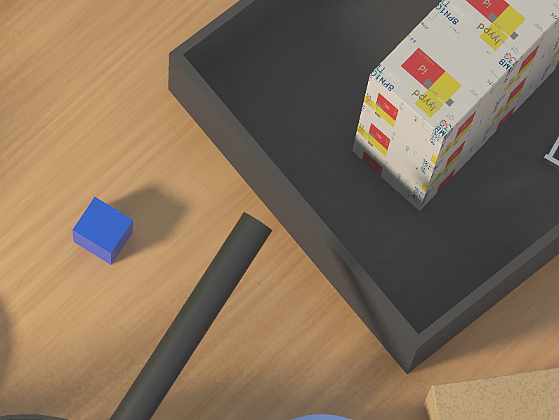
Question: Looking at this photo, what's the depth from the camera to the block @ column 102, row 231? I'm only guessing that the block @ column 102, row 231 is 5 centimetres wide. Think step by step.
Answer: True size ~ 3.5 cm
Edge pixels: (81, 217), (124, 244)
Apparent size = sqrt((124 - 81)**2 + (244 - 217)**2) = 51 px
Focal length ~ 2830 px
Distance from the camera = focal length * true size / apparent size = 2830 * 3.5 / 51 = 194.2 cm
